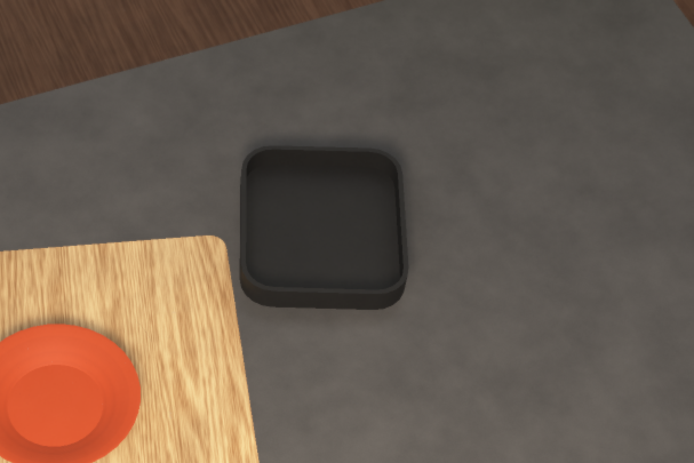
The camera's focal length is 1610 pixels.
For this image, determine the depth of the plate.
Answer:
1.38 m.
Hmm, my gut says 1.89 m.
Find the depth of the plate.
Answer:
1.38 m.
